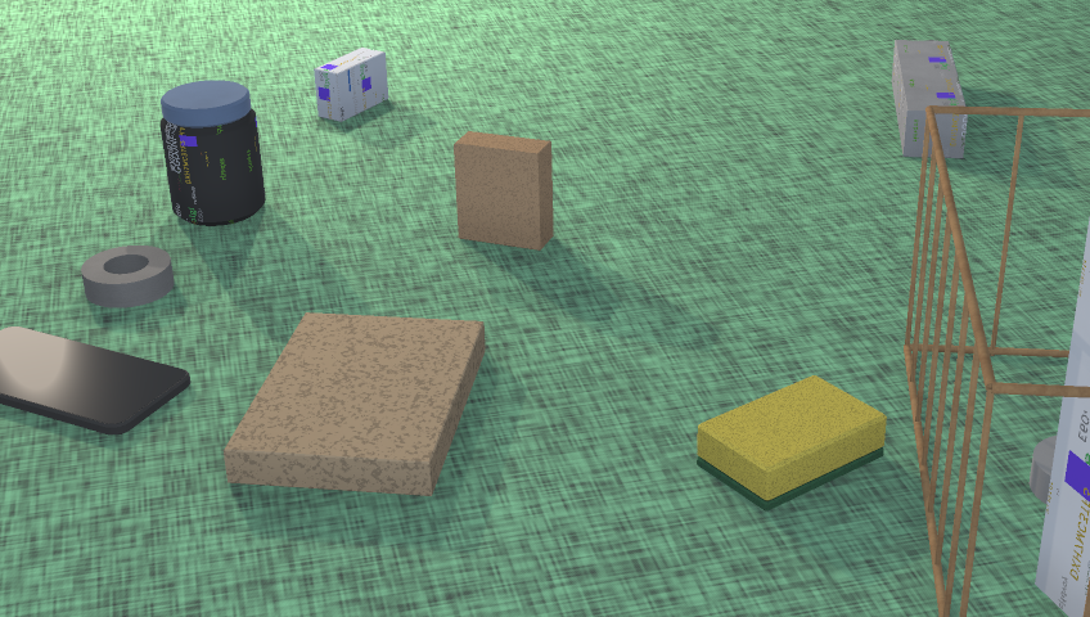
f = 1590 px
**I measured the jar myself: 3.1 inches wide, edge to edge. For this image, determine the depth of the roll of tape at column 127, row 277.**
48.3 inches.

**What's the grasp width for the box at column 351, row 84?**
2.2 inches

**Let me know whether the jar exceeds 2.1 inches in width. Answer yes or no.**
yes

